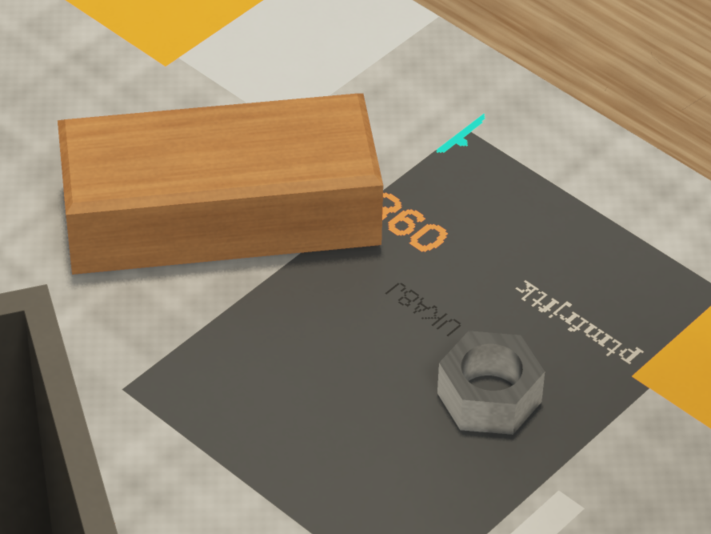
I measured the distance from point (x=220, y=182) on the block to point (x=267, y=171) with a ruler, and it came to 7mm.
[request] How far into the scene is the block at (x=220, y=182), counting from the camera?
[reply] 345mm.
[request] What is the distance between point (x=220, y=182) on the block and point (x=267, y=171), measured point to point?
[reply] 7mm.
